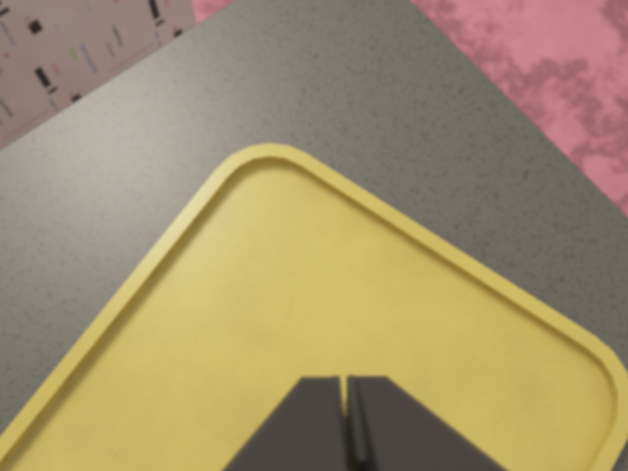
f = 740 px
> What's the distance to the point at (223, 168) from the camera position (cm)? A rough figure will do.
40 cm
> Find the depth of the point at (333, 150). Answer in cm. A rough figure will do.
42 cm
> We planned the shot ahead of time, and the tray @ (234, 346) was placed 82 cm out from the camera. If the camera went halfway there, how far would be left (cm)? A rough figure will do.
41 cm
